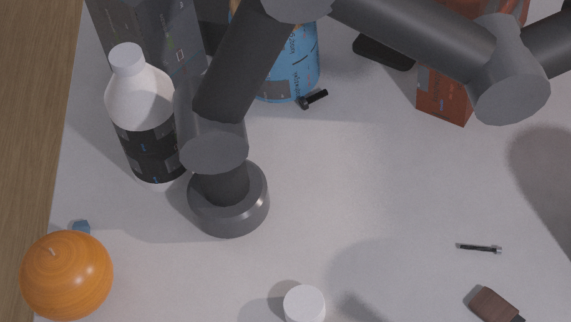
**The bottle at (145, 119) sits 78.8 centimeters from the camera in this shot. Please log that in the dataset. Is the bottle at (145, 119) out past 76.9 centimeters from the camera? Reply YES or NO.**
YES.

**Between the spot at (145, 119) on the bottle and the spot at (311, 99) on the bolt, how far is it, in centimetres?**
21.5

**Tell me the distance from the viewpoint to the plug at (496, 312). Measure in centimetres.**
76.1

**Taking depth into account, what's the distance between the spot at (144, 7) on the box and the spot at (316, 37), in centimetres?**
18.8

